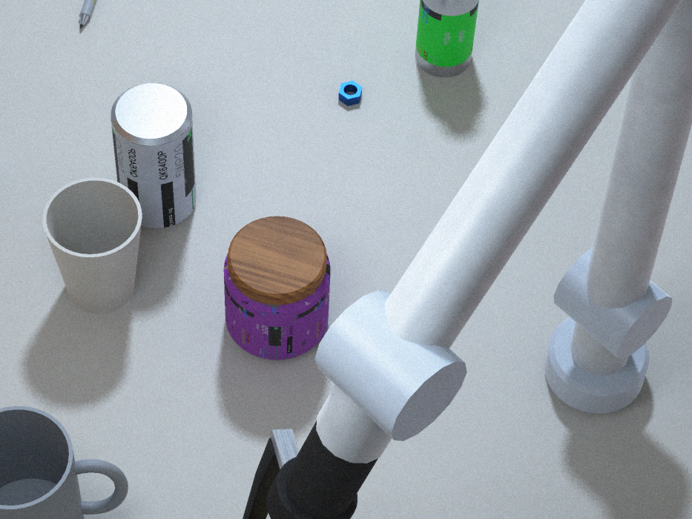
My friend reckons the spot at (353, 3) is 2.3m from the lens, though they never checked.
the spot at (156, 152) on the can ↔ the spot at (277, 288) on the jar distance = 0.16m
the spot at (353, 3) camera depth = 1.81m
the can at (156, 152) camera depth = 1.57m
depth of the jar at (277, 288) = 1.51m
